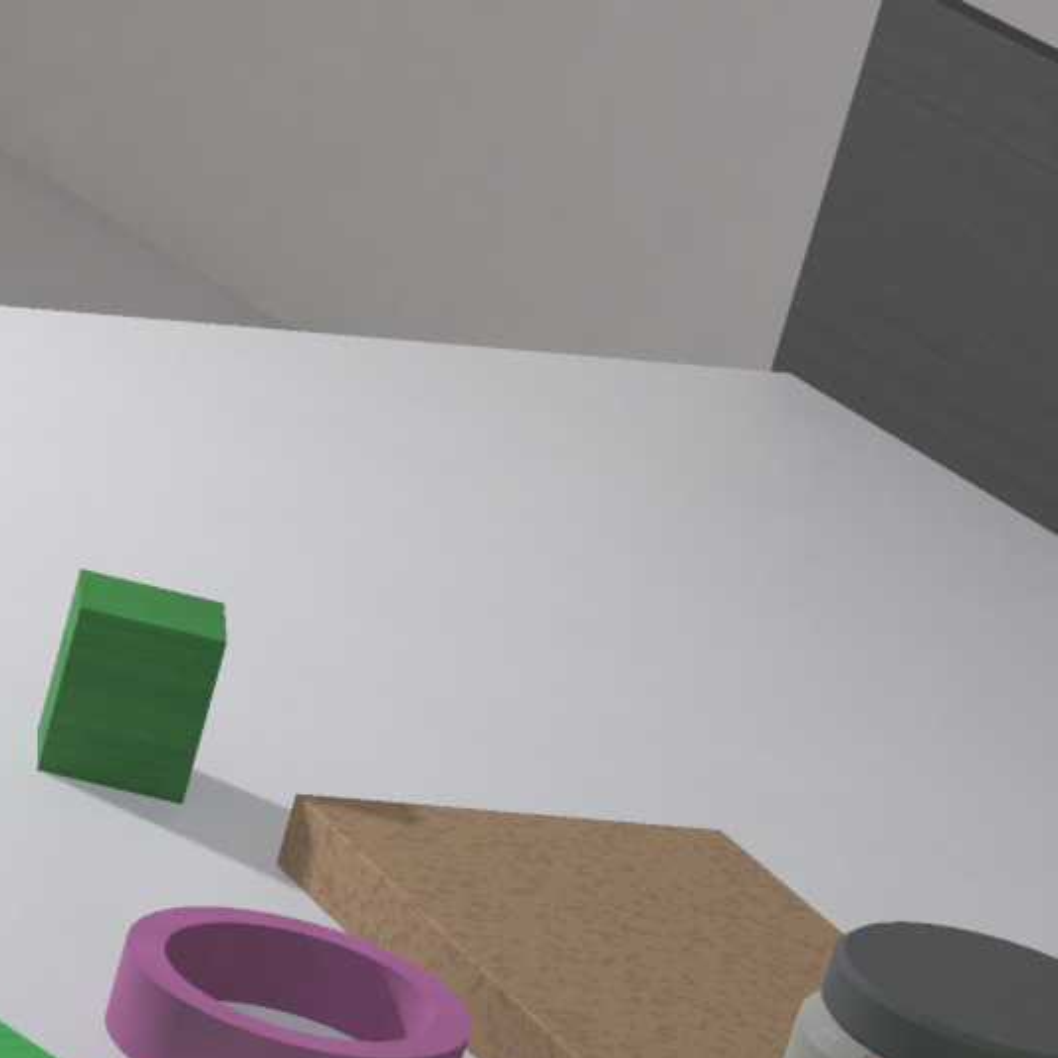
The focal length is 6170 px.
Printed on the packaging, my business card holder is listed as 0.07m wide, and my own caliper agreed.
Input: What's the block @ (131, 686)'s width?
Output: Approximately 0.05m
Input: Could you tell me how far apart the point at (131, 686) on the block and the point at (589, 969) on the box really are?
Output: Approximately 0.19m
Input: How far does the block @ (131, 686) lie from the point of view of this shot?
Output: Approximately 1.86m
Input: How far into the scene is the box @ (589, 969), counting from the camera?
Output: Approximately 1.75m
